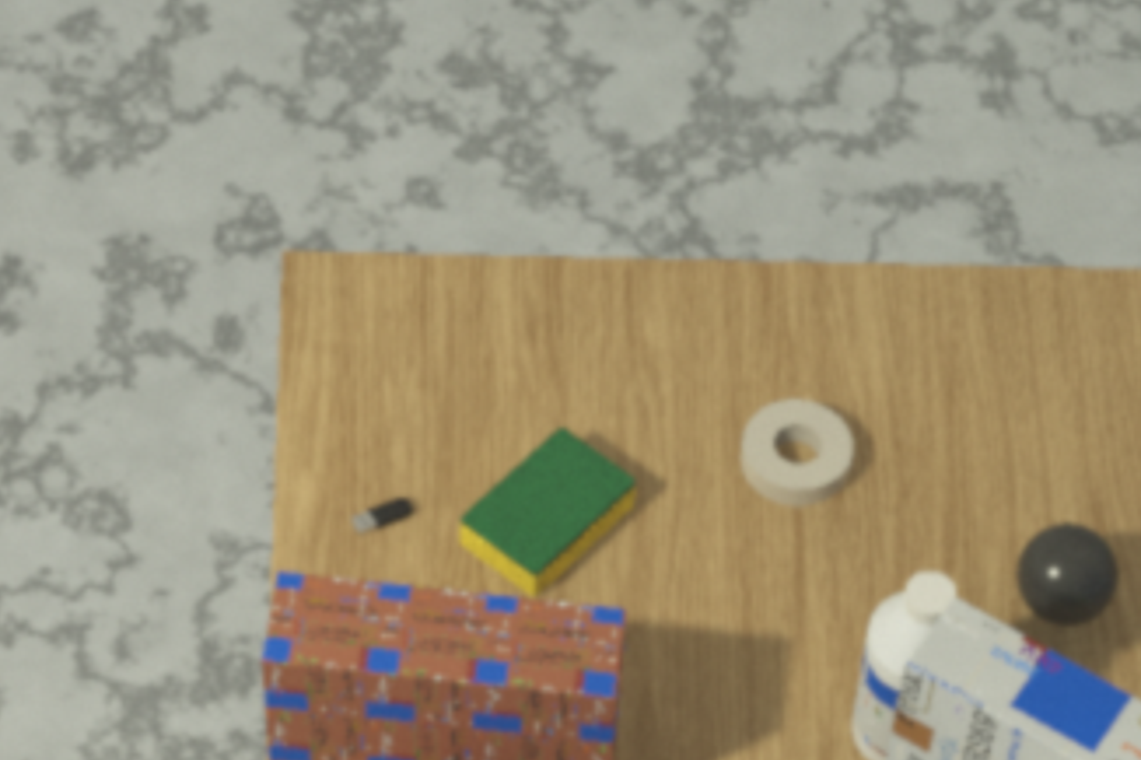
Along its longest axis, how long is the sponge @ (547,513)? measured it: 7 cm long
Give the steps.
Physical size = 7.0 cm (as stated)
Answer: 7.0 cm
